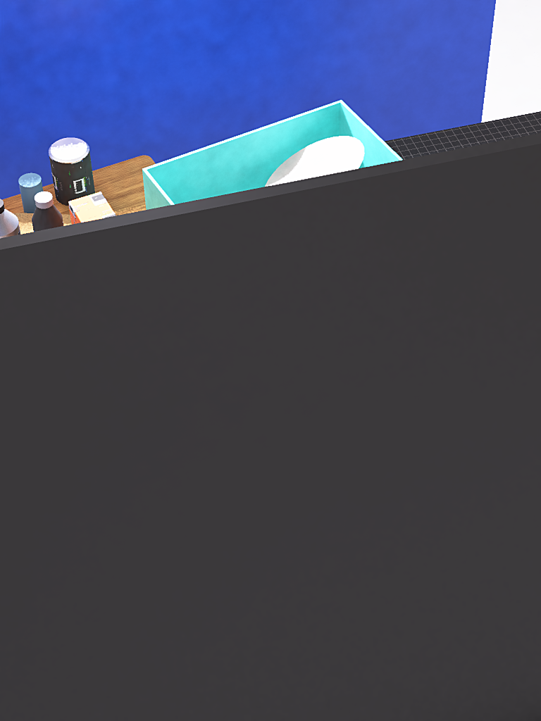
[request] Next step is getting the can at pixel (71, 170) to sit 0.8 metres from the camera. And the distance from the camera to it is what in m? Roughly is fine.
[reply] 2.5
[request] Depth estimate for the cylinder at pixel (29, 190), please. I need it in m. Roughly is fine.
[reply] 2.5
